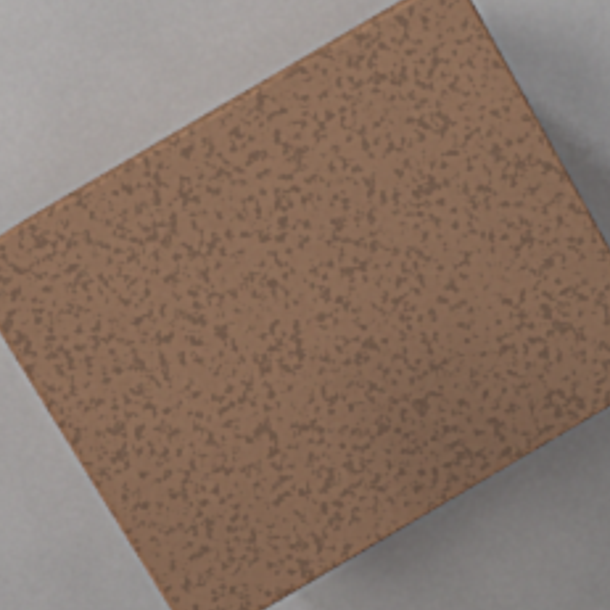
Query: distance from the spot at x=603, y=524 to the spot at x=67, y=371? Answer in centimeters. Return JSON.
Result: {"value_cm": 15.4}
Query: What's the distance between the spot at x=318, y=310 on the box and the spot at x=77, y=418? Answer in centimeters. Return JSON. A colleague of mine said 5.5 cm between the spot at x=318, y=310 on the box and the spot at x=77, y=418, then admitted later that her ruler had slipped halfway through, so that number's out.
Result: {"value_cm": 5.1}
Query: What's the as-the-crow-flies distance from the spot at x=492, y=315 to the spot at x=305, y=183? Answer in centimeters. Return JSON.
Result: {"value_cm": 4.5}
